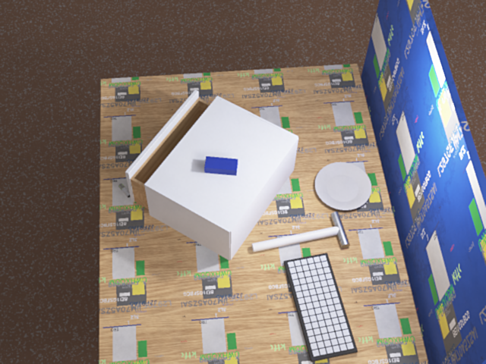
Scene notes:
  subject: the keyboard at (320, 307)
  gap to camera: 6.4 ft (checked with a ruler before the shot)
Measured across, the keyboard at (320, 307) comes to 0.4 ft.
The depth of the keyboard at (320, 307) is 6.4 ft.
